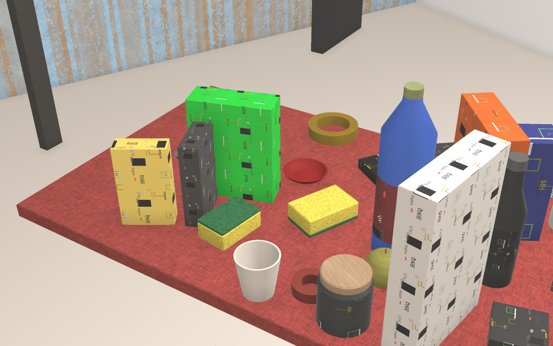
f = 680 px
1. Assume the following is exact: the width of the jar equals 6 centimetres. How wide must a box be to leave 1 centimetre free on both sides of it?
8 centimetres
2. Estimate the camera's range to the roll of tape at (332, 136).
109.5 centimetres
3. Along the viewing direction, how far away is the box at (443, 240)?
63.3 centimetres
